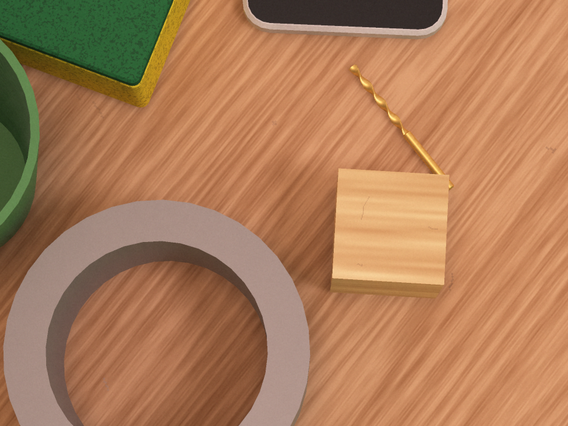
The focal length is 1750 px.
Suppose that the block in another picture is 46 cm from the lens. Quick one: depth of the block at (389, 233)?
The range from the camera to the block at (389, 233) is 61.4 cm.
